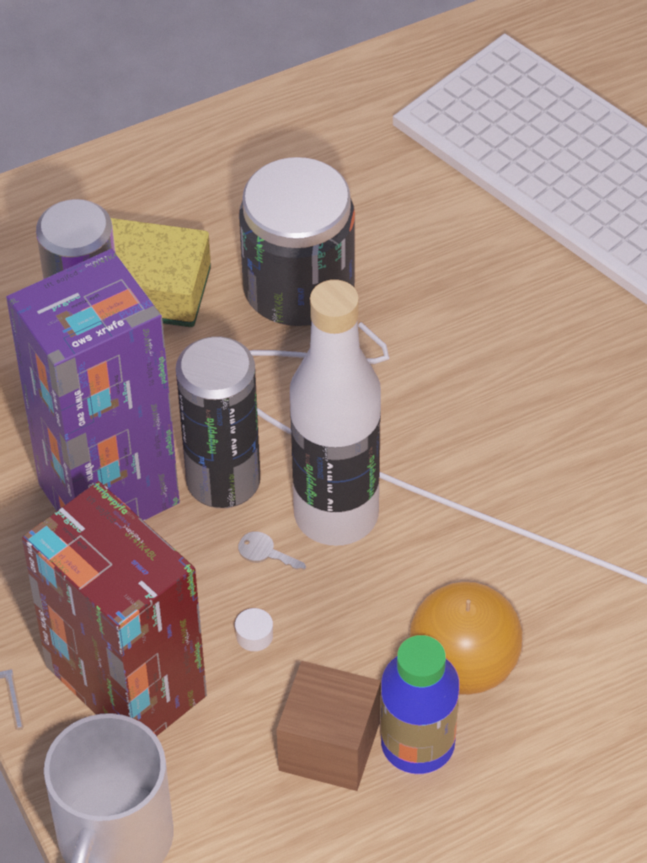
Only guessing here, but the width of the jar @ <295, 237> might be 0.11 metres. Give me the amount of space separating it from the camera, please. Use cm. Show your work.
Real size ~ 8.2 cm
Endpoints: (240, 241), (354, 241)
Size in the image = 354 - 240 = 114 px
Focal length ~ 2470 px
Depth = focal length * real size / size in the image = 2470 * 8.2 / 114 = 177.7 cm
